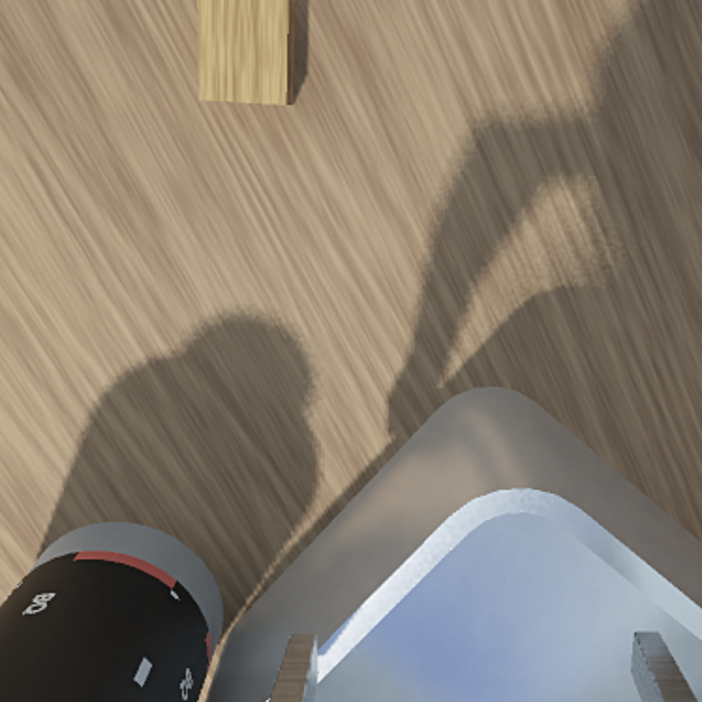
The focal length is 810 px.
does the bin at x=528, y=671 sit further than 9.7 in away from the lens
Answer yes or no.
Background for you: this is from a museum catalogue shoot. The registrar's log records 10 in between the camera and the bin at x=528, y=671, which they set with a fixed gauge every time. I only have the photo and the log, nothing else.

yes

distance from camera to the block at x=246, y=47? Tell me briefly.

The block at x=246, y=47 sits 7.6 in from the camera.

